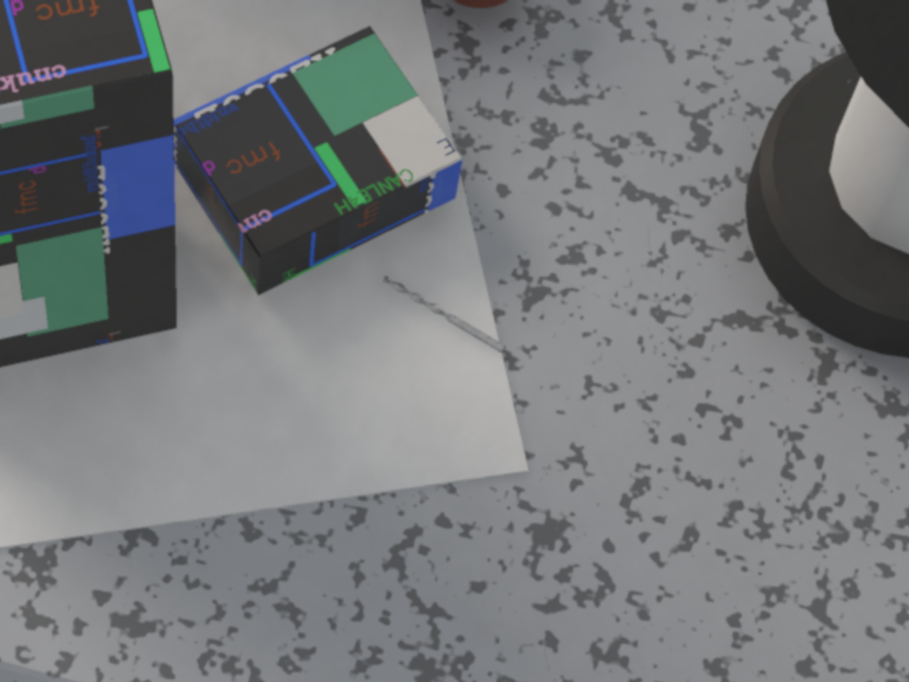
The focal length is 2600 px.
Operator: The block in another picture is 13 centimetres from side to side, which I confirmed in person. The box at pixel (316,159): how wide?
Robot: 9 centimetres.
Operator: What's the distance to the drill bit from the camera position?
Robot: 96.1 centimetres.
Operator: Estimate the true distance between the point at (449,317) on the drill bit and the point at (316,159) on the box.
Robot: 7.6 centimetres.
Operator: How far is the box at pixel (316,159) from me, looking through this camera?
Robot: 95.8 centimetres.
